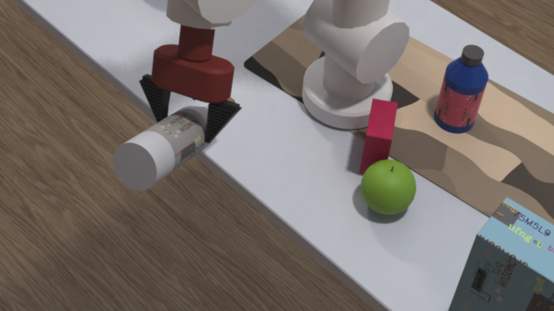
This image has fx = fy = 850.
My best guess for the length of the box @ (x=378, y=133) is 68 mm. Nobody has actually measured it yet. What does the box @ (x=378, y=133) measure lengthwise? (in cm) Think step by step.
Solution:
Depth ≈ 117.7 cm
Endpoints: (374, 162), (385, 101)
Apparent span = √((385 − 374)² + (162 − 101)²) = 62 px
Physical span = depth × apparent span ÷ focal length = 117.7 × 62 ÷ 850 = 8.6 cm
